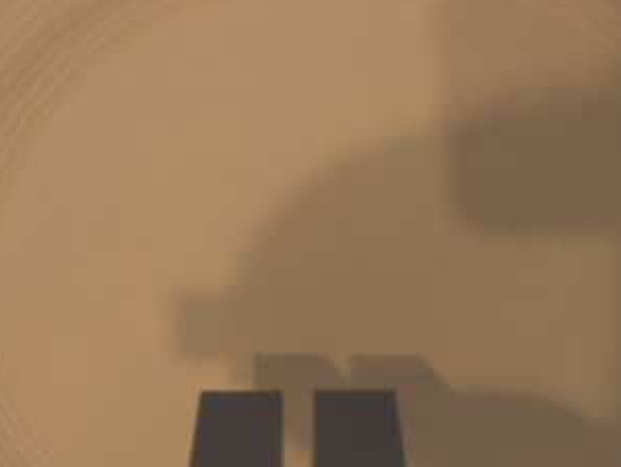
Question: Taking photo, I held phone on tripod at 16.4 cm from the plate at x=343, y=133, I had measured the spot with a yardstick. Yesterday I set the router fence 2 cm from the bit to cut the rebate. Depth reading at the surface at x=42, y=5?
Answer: 14.6 cm

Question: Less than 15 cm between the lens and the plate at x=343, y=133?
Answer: no

